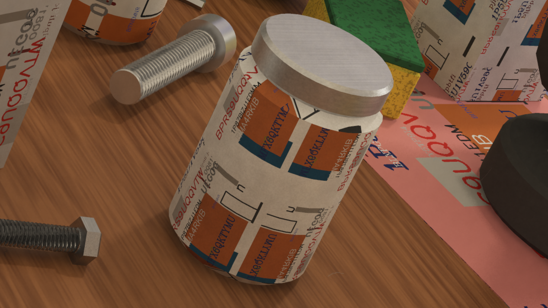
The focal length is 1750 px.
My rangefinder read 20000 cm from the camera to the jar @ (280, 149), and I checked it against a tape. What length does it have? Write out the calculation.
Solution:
20000 cm can't be right, so I'll go by the picture.
Distance from the camera ~ 81.6 cm
Endpoints: (218, 272), (340, 28)
Size in pixels = sqrt((340 - 218)**2 + (272 - 28)**2) = 273 px
Physical size = distance from the camera * size in pixels / focal length = 81.6 * 273 / 1750 = 12.7 cm
